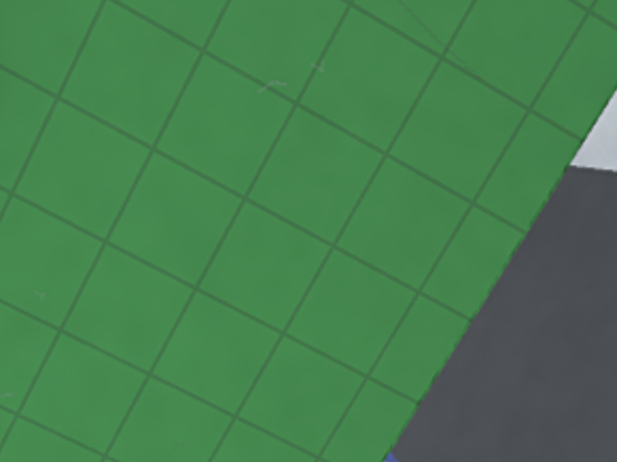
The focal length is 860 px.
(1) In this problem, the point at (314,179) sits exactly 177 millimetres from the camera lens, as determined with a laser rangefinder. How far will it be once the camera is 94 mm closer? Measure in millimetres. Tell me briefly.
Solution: It works out to 83 mm.
